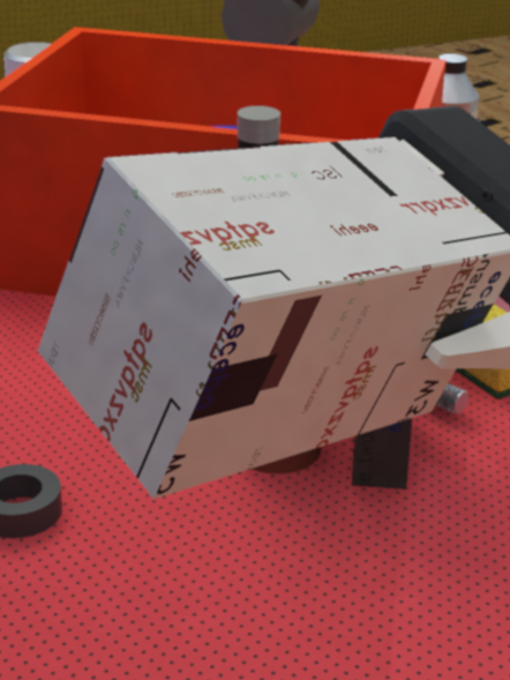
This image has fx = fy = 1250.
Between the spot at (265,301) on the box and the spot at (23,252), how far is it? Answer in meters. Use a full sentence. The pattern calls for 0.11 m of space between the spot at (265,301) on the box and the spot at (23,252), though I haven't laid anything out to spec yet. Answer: The distance from the spot at (265,301) on the box to the spot at (23,252) is 0.802 m.
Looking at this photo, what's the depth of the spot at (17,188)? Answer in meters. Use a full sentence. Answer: Seen from the camera, the spot at (17,188) lies at a depth of 1.073 m.
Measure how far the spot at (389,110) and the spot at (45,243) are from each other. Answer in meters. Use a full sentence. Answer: A string stretched from the spot at (389,110) to the spot at (45,243) would measure 0.368 m.
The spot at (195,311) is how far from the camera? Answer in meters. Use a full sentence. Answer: The depth at the spot at (195,311) is 0.338 m.
